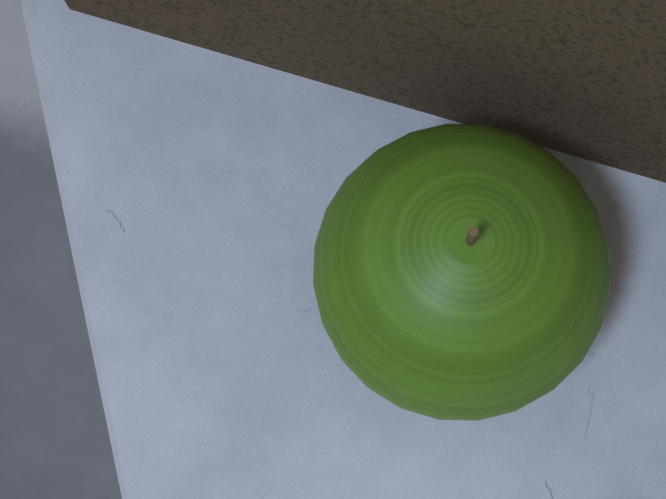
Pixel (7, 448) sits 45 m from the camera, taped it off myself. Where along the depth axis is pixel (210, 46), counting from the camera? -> 14.2 in.
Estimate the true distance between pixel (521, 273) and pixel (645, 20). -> 2.6 in.
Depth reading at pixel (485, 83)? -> 12.5 in.
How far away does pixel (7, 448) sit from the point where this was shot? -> About 44.8 in, going by the photo. Is 45 m a typo?
